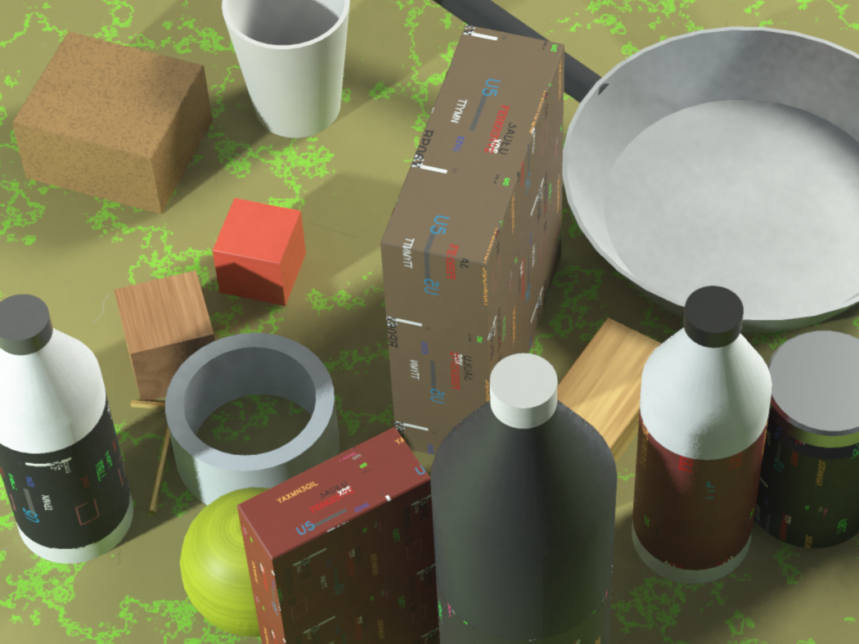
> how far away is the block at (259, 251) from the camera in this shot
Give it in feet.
Approximately 4.7ft.
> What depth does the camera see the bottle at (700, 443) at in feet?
Approximately 4.1ft.
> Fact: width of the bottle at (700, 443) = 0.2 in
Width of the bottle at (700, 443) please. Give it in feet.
Roughly 0.2ft. The 0.2 in figure must have the wrong number or unit.
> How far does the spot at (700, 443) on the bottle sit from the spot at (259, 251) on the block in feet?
Approximately 1.1ft.
